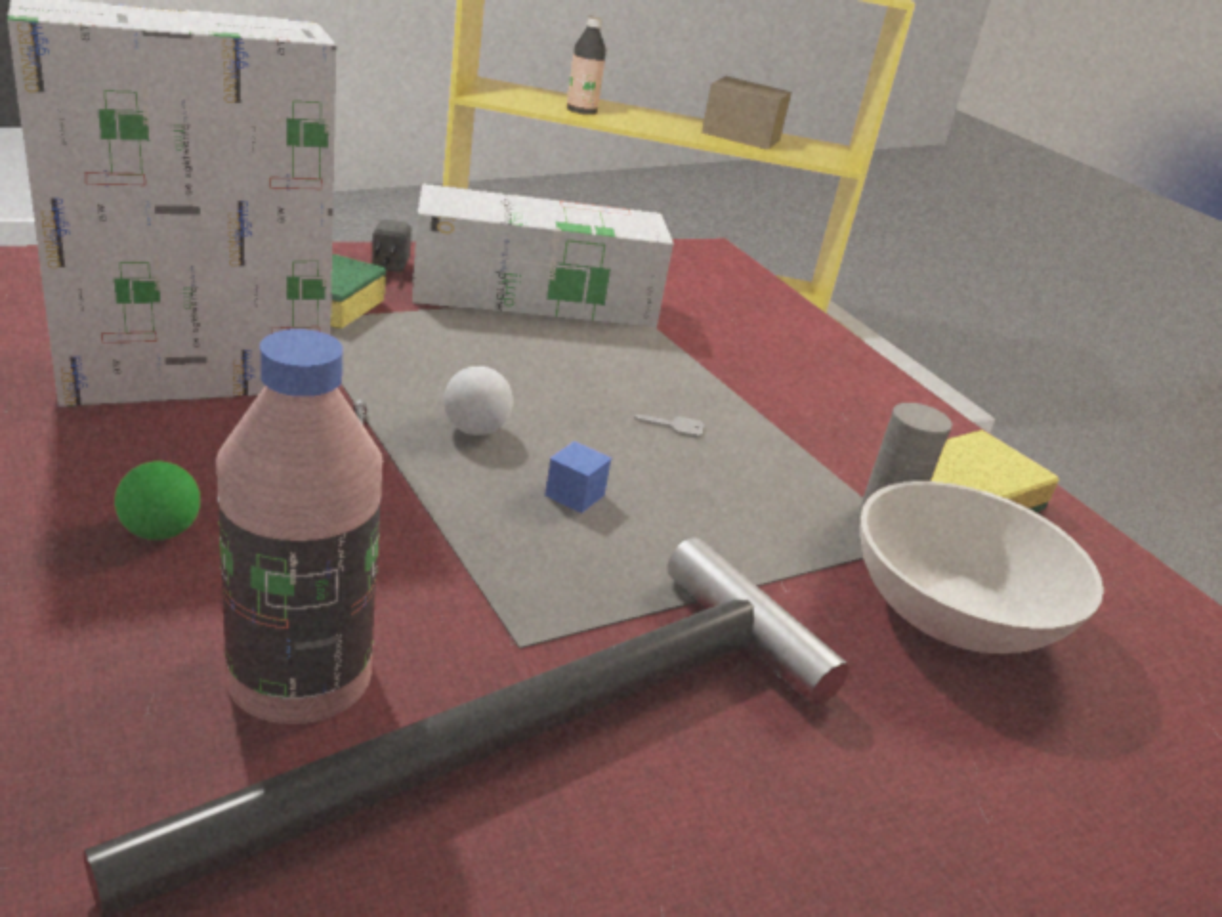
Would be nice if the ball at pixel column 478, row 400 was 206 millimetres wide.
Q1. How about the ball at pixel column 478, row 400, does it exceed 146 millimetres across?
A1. no

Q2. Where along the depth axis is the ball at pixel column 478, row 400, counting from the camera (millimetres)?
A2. 650 millimetres

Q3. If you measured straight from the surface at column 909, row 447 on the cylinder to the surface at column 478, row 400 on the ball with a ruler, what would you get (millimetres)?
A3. 265 millimetres

